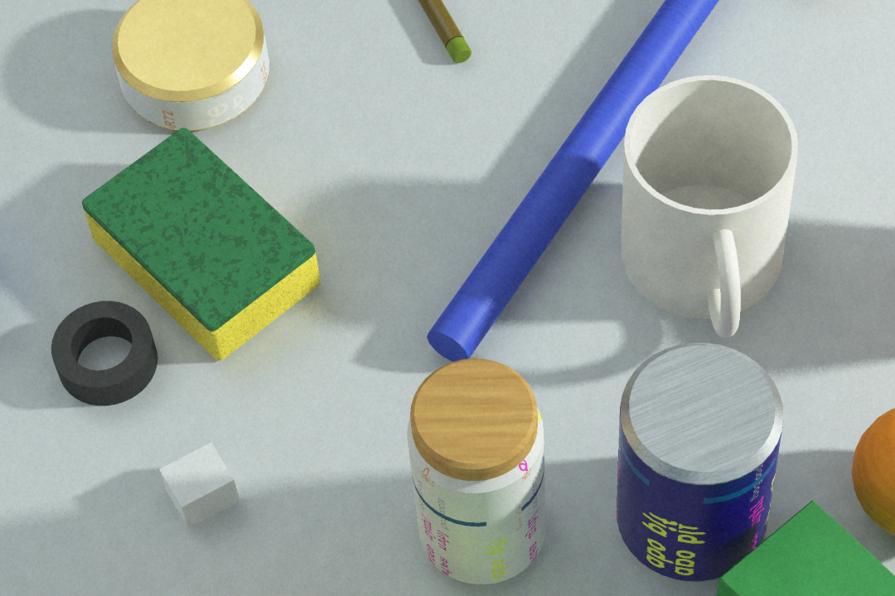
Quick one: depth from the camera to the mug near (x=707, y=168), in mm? The camera is 1214 millimetres from the mug near (x=707, y=168).
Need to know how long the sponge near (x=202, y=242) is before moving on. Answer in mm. I make the sponge near (x=202, y=242) about 116 millimetres.
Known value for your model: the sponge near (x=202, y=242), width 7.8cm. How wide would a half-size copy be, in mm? It works out to 39 millimetres.
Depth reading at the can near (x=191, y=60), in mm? The depth is 1260 millimetres.
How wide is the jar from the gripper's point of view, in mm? 61 millimetres
